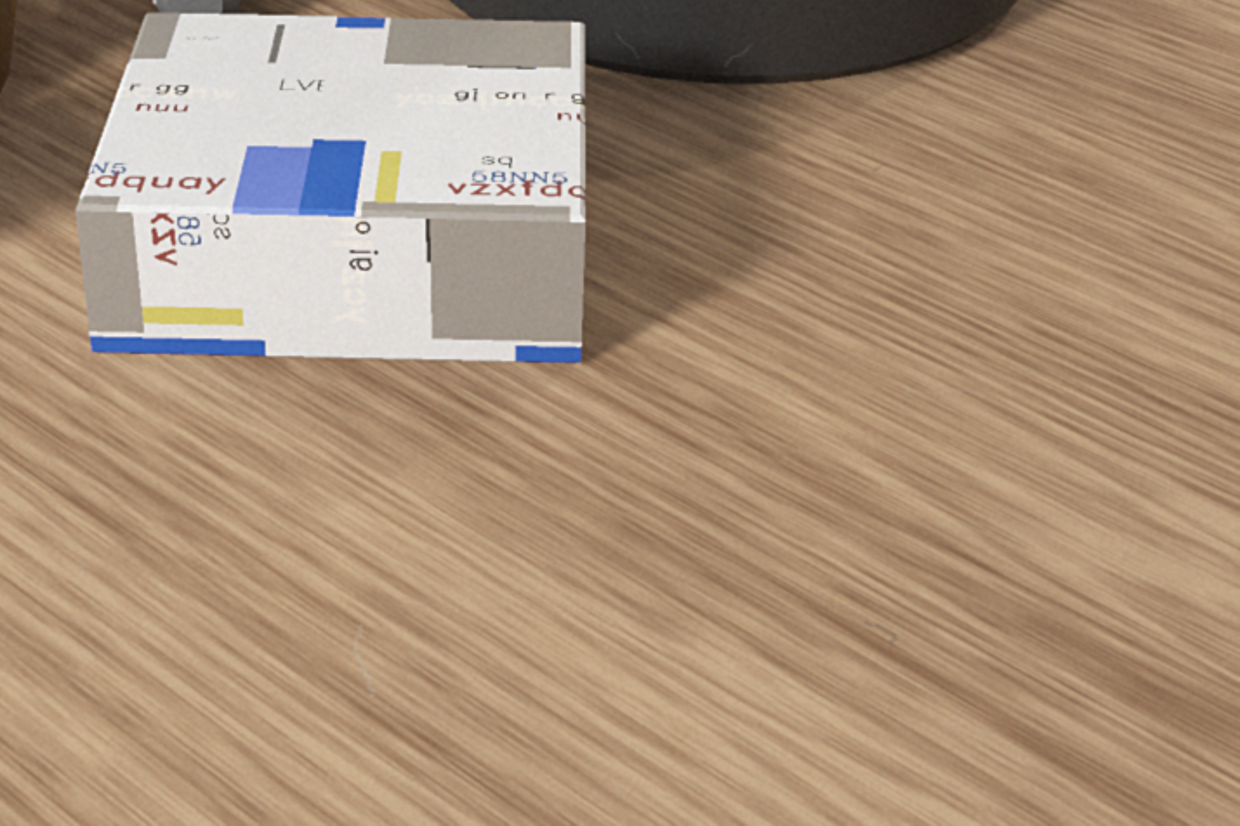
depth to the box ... 13.8 inches
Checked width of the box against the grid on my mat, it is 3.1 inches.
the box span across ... 3.1 inches
